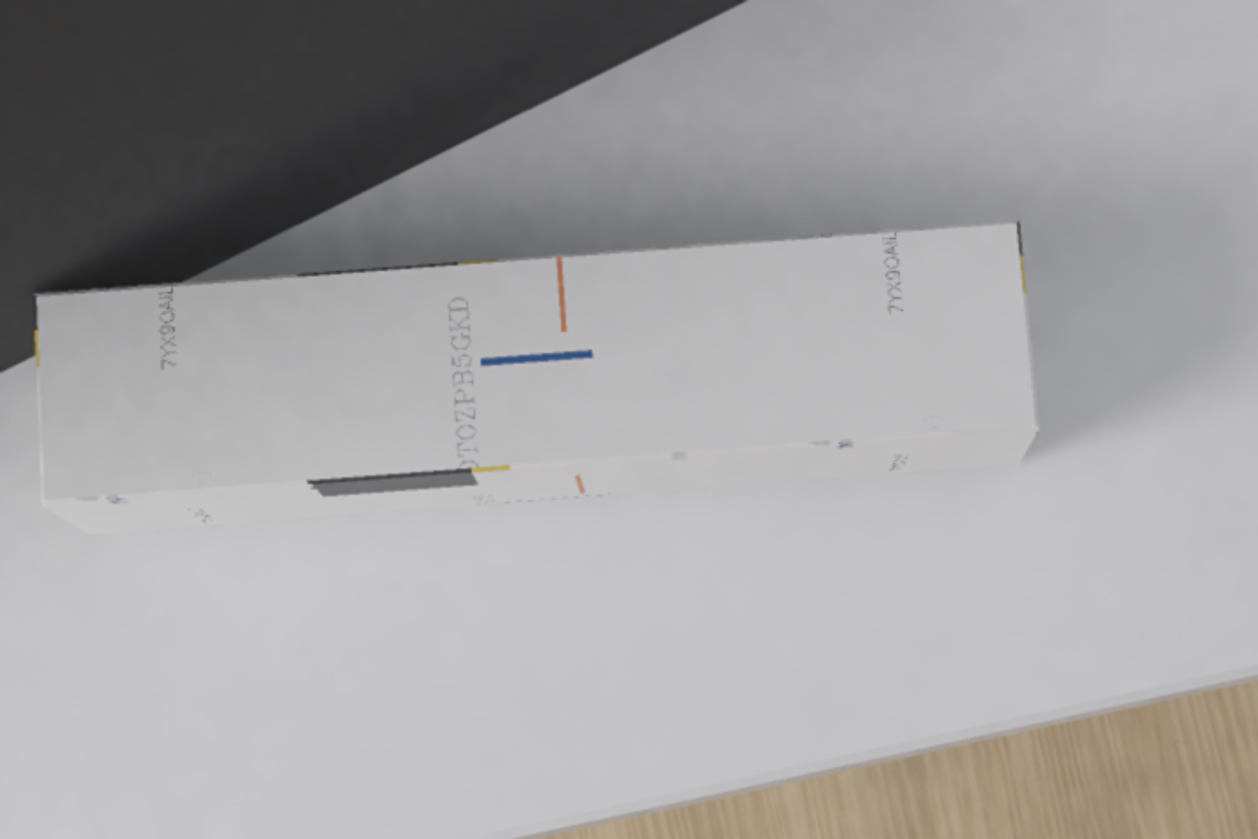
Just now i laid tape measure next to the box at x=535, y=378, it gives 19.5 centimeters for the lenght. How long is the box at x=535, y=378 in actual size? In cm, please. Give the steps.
Physical size = 19.5 cm (your figure)
So the length is 19.5 cm.
